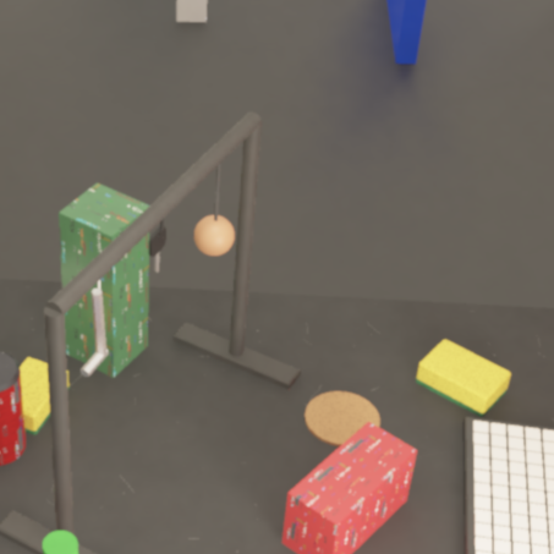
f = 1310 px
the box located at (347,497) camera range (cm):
132
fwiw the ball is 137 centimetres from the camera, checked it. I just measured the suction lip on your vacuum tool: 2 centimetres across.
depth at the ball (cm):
137
